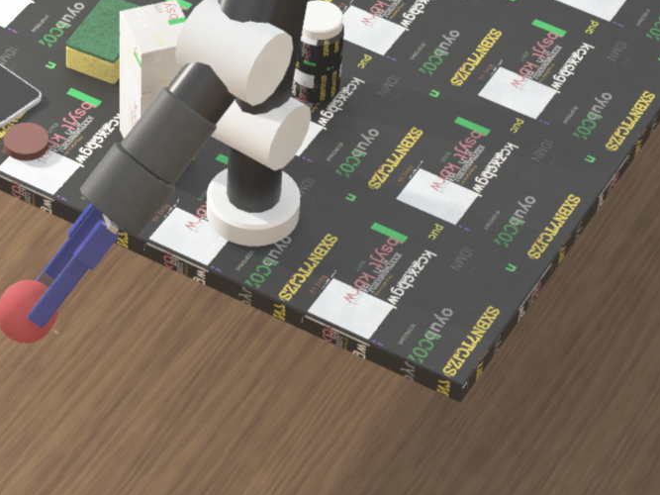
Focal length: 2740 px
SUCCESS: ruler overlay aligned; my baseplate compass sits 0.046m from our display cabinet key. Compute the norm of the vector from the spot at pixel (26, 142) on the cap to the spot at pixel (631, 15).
roughly 0.78m
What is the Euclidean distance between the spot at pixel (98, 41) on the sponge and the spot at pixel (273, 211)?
Around 0.34m, point to point.
